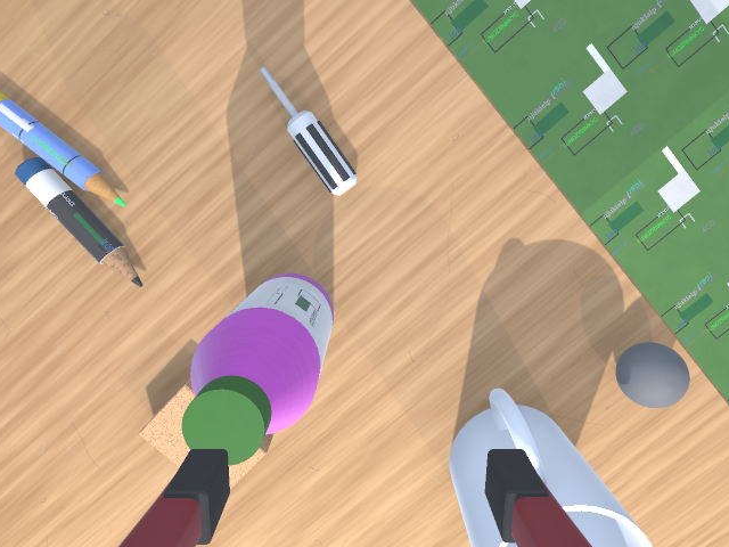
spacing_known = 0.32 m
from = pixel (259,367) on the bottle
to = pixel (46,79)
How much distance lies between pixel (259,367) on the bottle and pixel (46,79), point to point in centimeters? 32 centimetres
